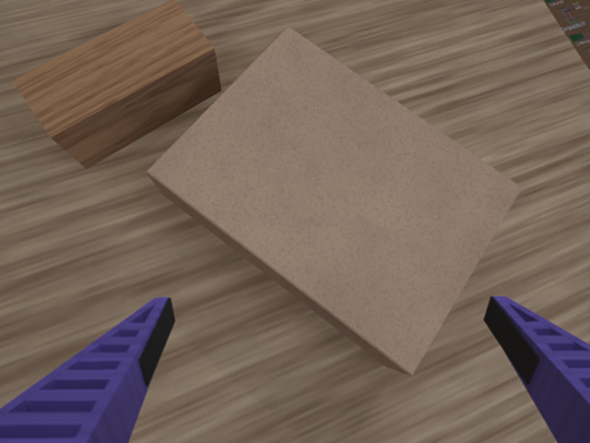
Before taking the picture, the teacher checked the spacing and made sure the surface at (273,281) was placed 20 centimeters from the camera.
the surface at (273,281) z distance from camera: 20 centimeters
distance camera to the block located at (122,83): 18.3 centimeters
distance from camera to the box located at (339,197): 17.9 centimeters
